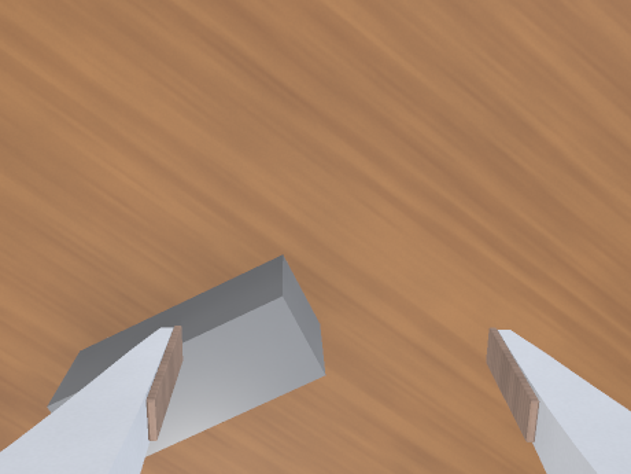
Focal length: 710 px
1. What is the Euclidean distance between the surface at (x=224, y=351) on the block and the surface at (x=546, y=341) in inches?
5.1
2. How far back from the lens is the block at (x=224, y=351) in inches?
9.3
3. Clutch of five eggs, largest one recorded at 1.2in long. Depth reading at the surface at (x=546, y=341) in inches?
11.2
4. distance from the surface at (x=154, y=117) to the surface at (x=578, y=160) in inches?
6.1
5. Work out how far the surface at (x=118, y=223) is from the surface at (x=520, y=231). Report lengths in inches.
5.9
